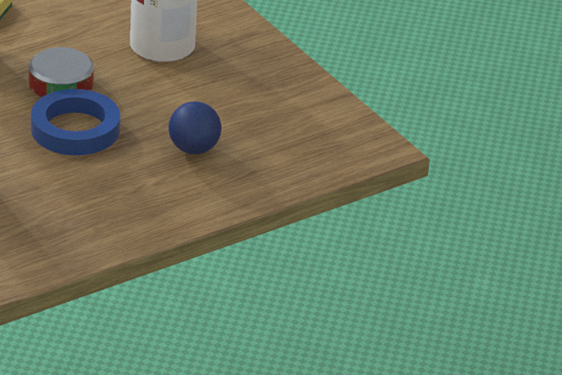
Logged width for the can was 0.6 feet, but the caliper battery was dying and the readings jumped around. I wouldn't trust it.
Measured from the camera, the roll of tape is 10.3 feet away.
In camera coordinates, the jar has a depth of 10.8 feet.
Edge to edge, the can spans 0.3 feet.
